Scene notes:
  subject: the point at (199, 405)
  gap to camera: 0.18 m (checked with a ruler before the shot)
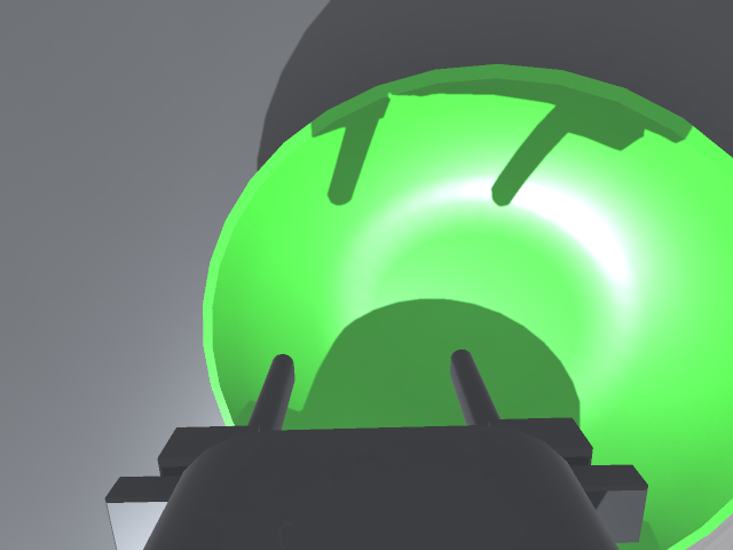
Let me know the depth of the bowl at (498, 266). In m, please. Approximately 0.138 m
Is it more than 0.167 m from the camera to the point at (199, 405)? Yes
